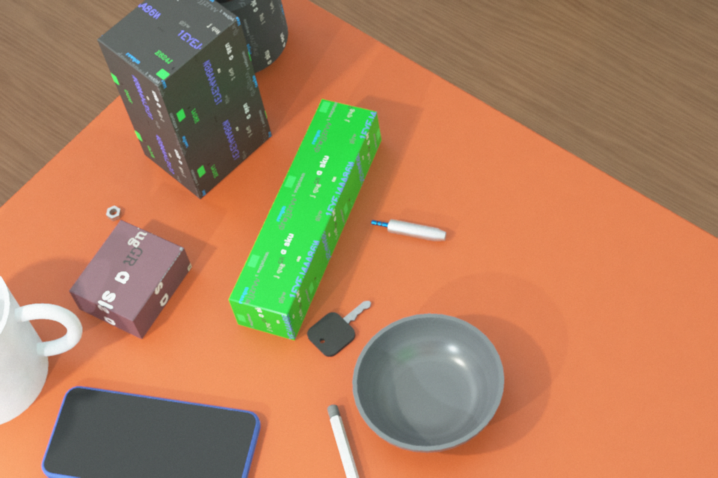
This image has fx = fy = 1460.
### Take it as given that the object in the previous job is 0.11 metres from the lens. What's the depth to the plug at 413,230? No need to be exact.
1.05 metres from the camera.

